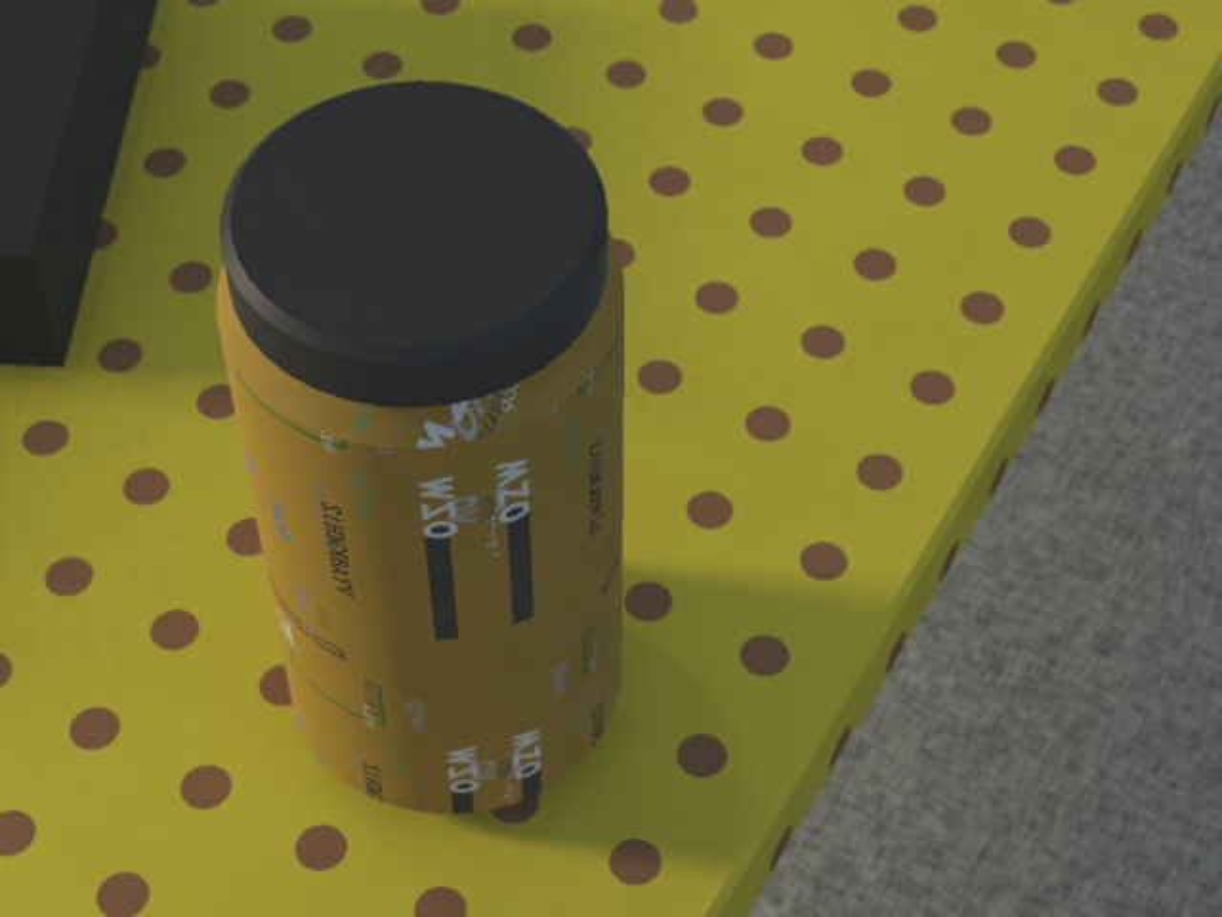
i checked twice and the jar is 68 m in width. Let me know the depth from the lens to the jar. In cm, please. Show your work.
68 m can't be right, so I'll go by the picture.
Actual size ≈ 6.8 cm
Edge pixels: (243, 447), (623, 447)
Apparent size = 623 − 243 = 380 px
Focal length ≈ 2400 px
Depth = focal length × actual size ÷ apparent size = 2400 × 6.8 ÷ 380 = 42.9 cm
